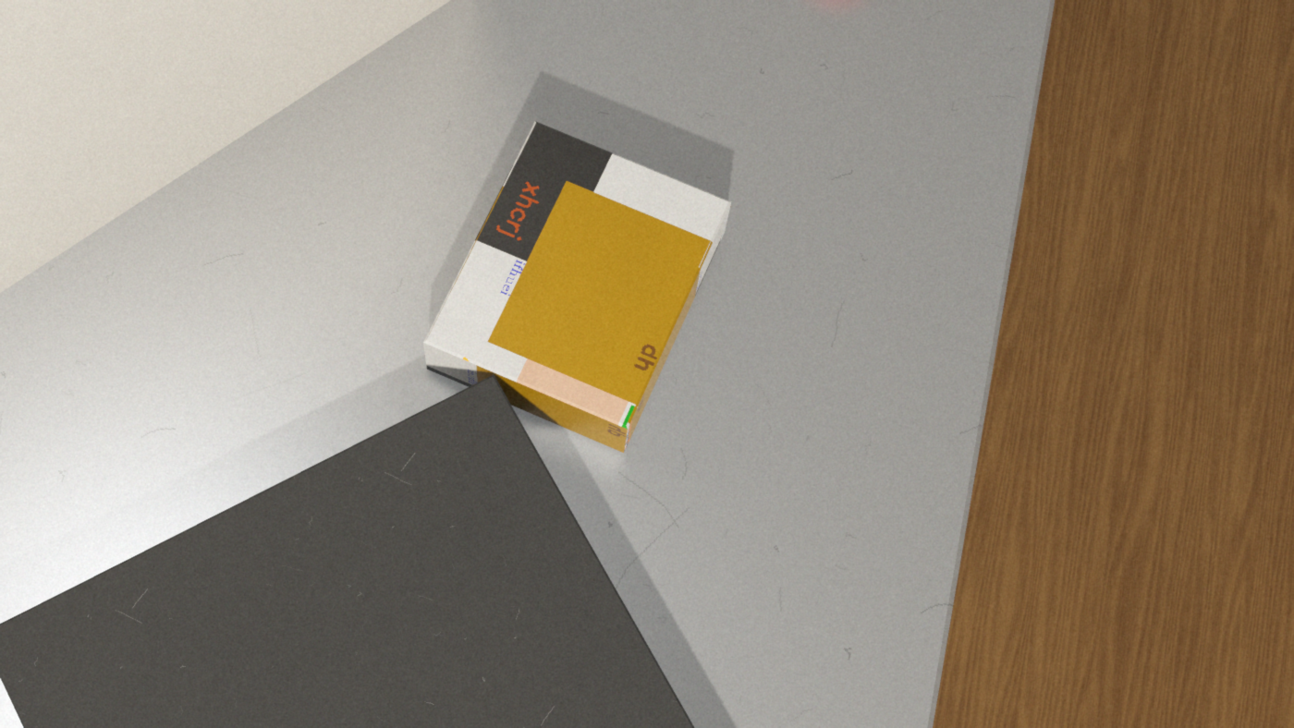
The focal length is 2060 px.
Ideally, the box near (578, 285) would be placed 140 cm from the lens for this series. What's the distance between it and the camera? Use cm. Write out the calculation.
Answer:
Physical size ≈ 7.6 cm
Opposite edges: (476, 238), (678, 330)
Size in pixels = √((678 - 476)² + (330 - 238)²) = 222 px
Depth = focal length × physical size / size in pixels = 2060 × 7.6 / 222 = 70.5 cm
